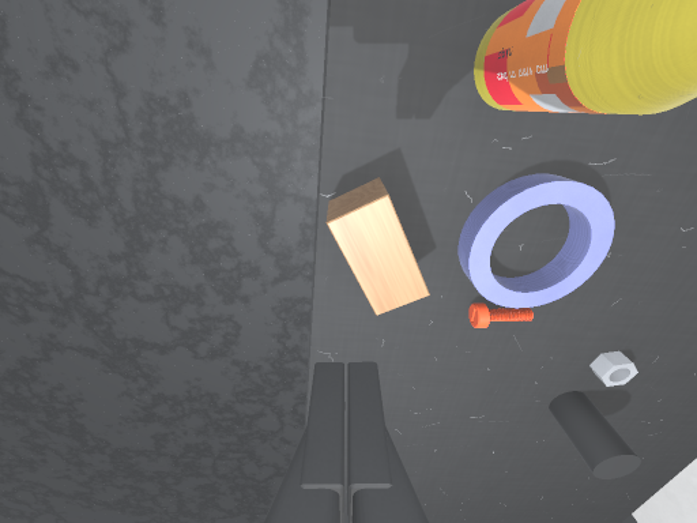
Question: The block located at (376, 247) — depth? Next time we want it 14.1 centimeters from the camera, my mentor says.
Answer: about 19.3 centimeters

